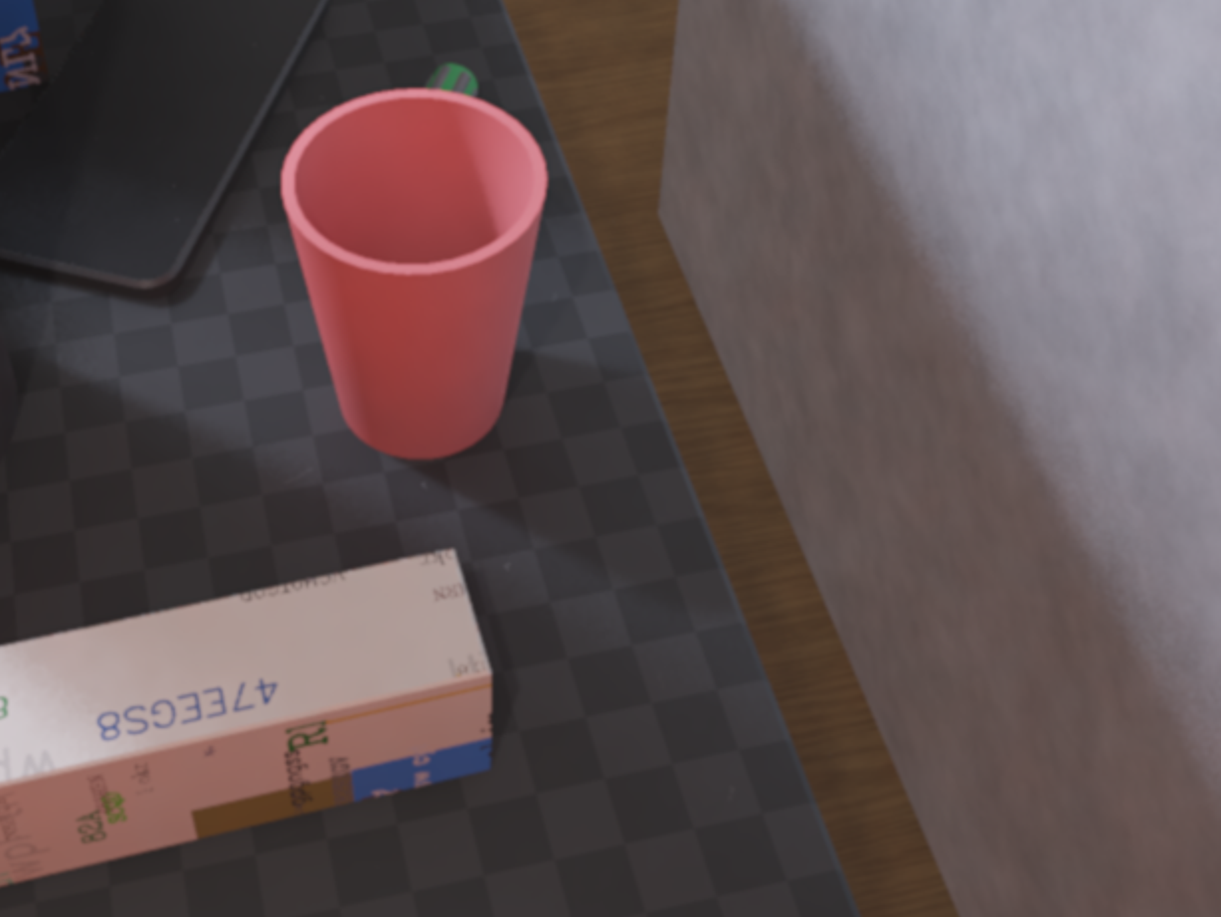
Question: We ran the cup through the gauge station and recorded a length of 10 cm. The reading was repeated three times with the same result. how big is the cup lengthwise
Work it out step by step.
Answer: True size ~ 10.0 cm (from the question)
There's nothing to calculate: the length is 10.0 cm.
